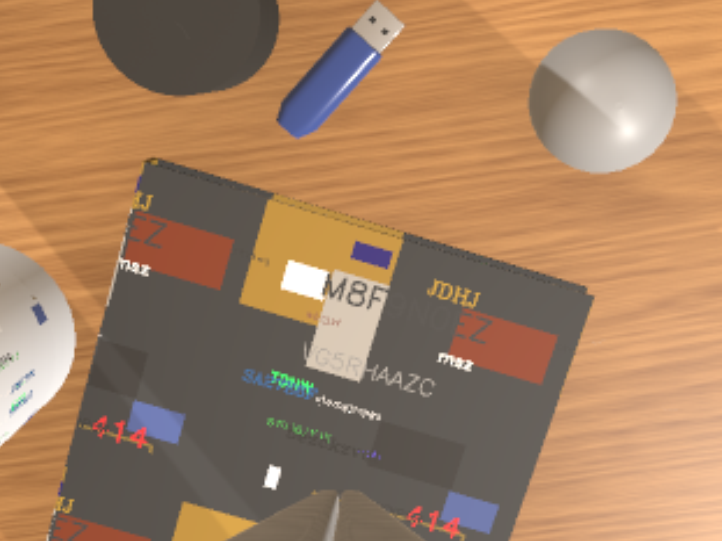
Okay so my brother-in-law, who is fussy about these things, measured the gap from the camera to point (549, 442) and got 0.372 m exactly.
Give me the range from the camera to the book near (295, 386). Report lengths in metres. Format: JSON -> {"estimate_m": 0.357}
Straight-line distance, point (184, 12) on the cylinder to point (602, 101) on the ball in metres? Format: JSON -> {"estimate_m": 0.162}
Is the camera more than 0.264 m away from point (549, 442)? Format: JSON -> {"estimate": true}
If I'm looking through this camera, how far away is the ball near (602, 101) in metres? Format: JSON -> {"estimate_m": 0.271}
